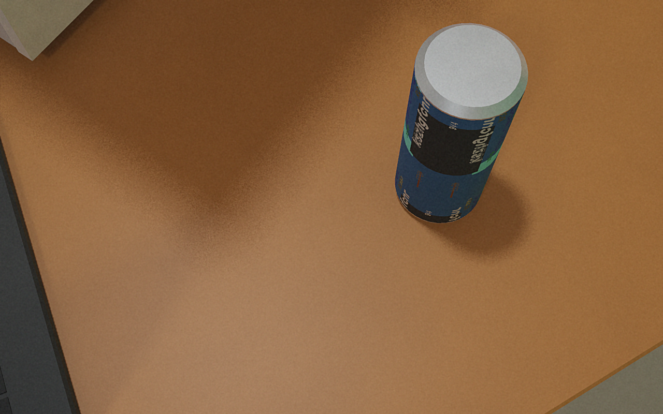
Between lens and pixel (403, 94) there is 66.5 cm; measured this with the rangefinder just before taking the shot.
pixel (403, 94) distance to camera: 66.5 cm
